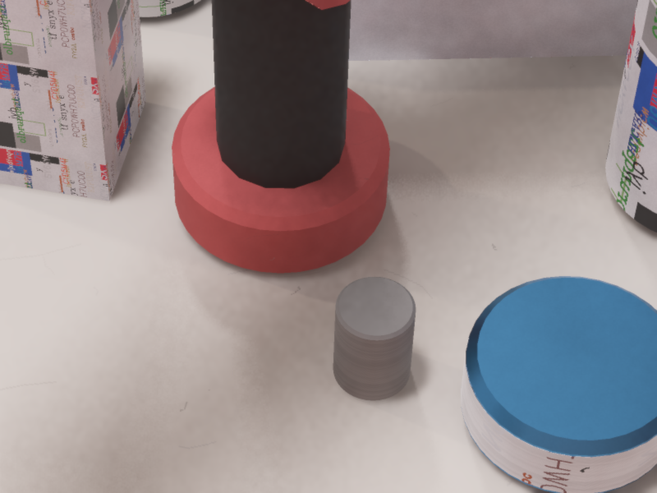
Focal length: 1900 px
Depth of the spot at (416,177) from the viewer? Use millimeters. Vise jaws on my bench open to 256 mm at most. 828
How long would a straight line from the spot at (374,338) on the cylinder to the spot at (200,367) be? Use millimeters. 81
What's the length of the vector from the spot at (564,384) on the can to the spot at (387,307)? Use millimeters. 73
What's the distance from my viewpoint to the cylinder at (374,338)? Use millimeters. 720
